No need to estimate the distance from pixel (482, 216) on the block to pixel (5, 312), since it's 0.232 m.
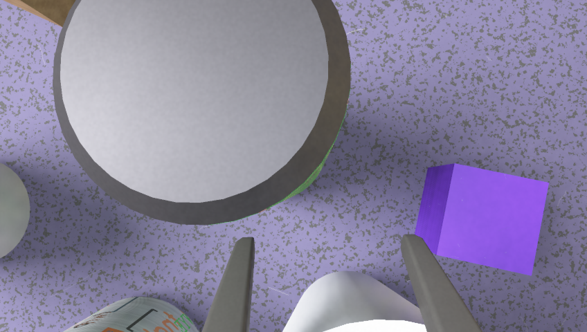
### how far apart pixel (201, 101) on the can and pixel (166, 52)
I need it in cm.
1cm

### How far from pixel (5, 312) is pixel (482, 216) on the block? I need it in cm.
23.2cm

